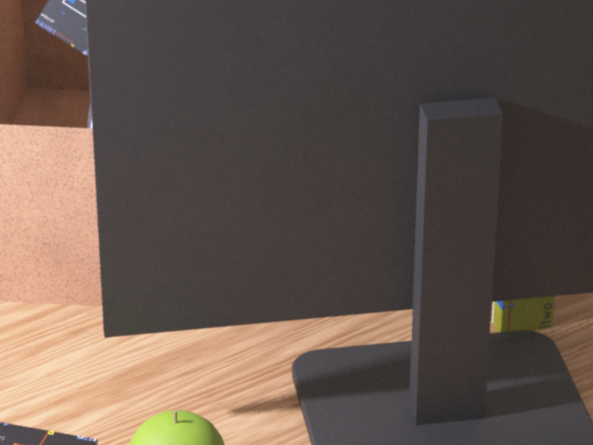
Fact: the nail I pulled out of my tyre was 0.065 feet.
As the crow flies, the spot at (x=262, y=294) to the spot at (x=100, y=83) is 0.7 feet.
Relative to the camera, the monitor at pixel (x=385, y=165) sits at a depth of 5.2 feet.
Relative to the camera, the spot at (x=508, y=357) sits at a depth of 5.8 feet.
